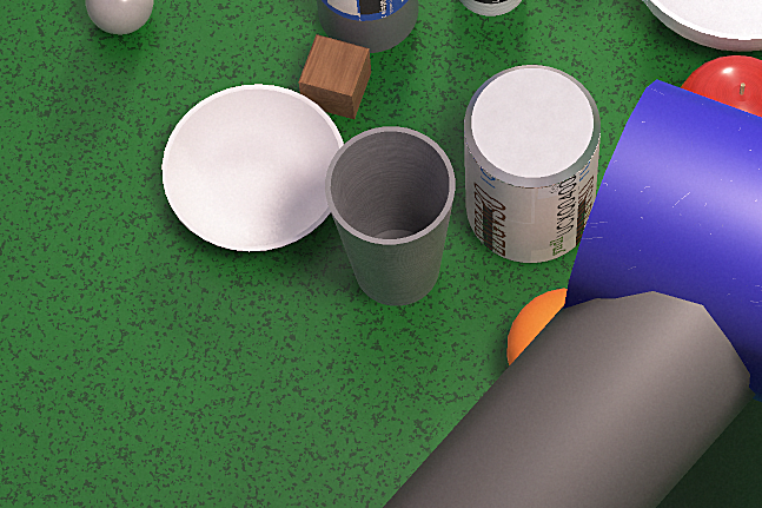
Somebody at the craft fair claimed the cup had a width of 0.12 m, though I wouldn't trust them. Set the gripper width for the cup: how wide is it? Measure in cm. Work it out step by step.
Depth: about 147.9 cm
Endpoints: (341, 235), (453, 192)
Span in pixels = sqrt((453 - 341)^2 + (235 - 192)^2) = 120 px
Focal length: about 2760 px
Physical span = depth * span in pixels / focal length = 147.9 * 120 / 2760 = 6.4 cm
